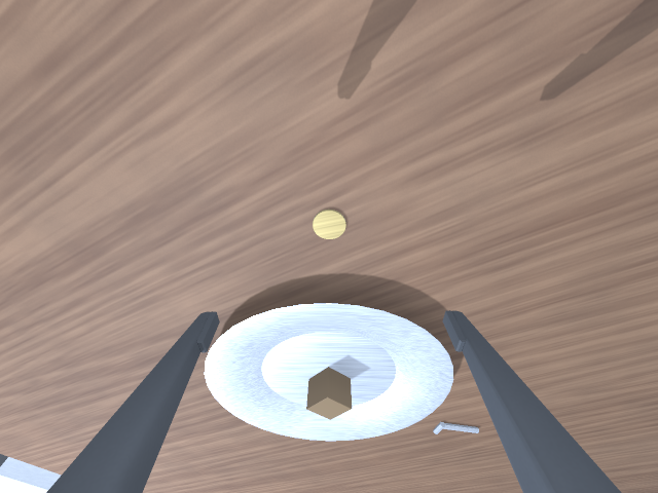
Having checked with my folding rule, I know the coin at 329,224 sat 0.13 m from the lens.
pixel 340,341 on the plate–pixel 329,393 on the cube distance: 0.034 m
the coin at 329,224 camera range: 0.13 m
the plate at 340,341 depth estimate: 0.176 m
